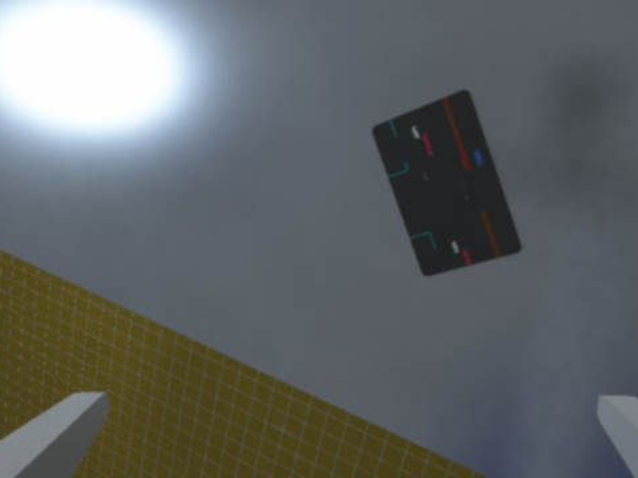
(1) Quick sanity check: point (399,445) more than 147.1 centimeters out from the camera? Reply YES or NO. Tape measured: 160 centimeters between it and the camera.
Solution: YES
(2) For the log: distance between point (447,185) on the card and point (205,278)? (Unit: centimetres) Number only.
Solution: 19.3
